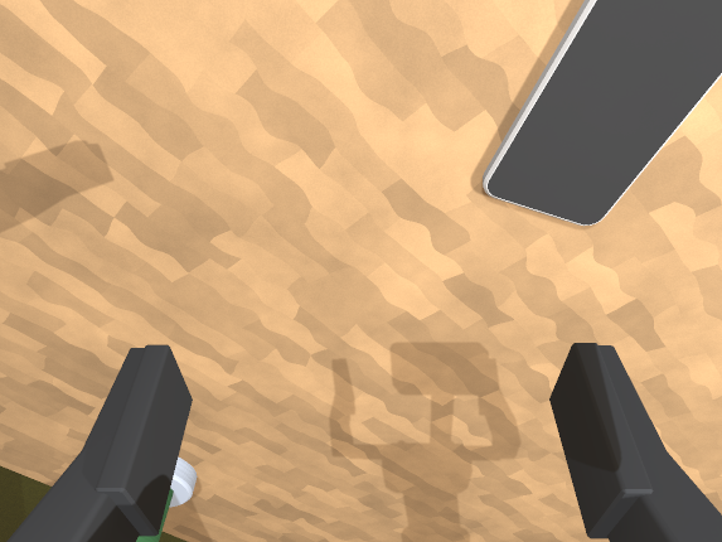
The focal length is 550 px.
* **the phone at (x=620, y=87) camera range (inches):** 10
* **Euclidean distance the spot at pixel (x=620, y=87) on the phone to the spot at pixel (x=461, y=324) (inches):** 7
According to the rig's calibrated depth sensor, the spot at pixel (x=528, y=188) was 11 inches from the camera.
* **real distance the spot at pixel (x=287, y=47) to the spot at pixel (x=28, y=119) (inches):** 6
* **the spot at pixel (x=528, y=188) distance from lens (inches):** 11
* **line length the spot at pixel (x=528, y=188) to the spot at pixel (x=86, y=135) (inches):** 9
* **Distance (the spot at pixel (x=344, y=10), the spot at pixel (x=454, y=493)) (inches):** 18
